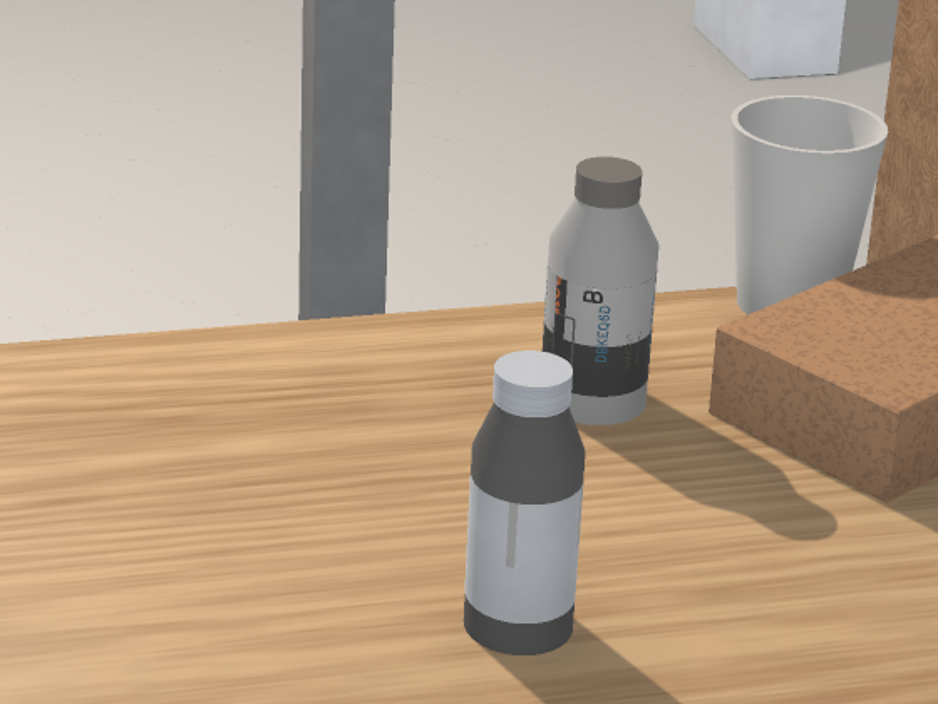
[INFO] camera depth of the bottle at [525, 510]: 0.891 m
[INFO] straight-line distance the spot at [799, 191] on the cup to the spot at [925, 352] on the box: 0.118 m
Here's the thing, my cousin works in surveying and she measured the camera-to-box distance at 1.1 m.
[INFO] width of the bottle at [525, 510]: 0.044 m
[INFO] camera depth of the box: 1.1 m
